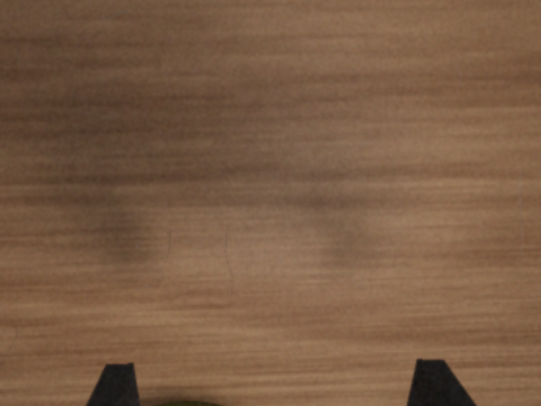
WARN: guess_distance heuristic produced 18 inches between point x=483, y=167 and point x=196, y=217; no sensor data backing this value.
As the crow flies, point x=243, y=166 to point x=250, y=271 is 2.2 inches.
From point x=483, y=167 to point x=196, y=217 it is 5.5 inches.
